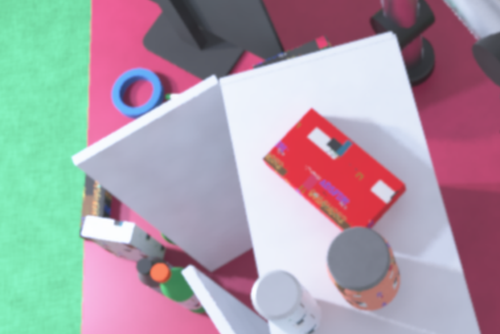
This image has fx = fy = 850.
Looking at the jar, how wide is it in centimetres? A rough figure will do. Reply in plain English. The width of the jar is 7 centimeters.
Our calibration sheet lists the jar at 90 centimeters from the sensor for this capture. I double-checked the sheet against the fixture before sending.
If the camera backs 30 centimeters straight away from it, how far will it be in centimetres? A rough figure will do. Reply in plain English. Going by the figure you gave, it's 120 centimeters.
